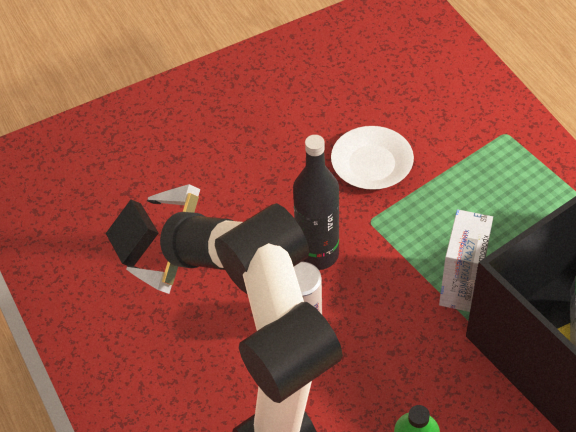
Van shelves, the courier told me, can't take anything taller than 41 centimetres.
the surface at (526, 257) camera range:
180 centimetres
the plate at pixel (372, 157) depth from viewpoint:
212 centimetres
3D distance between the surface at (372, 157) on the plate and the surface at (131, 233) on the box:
63 centimetres
